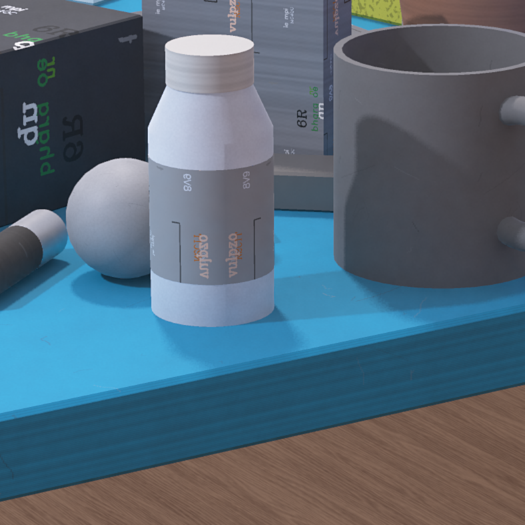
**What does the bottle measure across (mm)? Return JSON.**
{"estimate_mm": 42}

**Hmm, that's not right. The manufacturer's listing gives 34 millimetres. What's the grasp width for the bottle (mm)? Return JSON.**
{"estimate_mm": 34}

